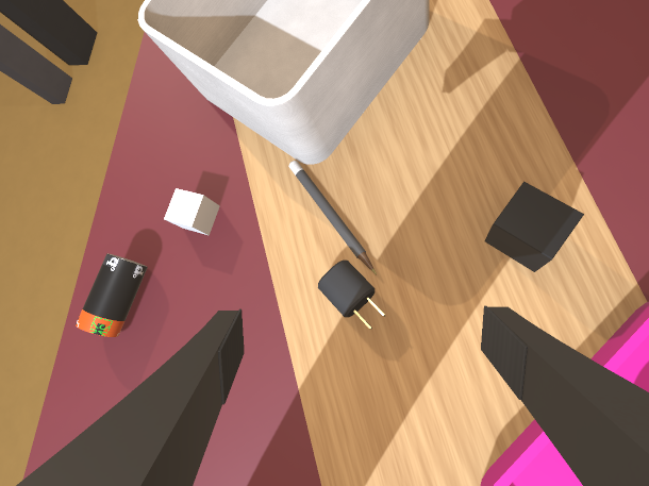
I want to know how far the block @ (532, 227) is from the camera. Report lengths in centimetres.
Approximately 24.7cm.

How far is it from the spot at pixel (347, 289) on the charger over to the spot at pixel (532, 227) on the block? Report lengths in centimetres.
Approximately 12.3cm.

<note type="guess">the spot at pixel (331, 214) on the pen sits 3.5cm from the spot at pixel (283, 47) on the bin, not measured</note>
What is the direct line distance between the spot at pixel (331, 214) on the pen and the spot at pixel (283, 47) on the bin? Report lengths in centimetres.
Approximately 17.1cm.

